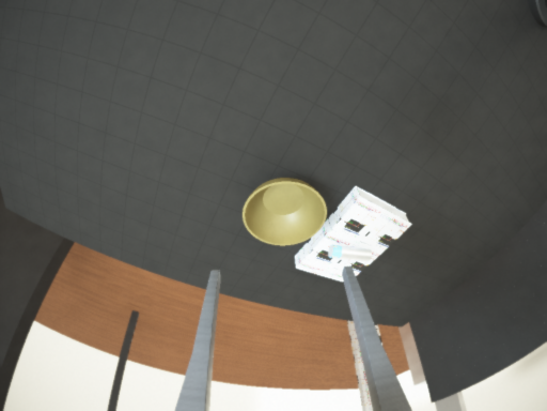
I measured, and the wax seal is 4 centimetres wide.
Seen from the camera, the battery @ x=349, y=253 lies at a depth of 40 centimetres.
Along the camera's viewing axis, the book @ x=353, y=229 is 39 centimetres out.
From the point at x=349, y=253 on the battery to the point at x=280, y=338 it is 244 centimetres.
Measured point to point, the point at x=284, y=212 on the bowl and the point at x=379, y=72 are 24 centimetres apart.
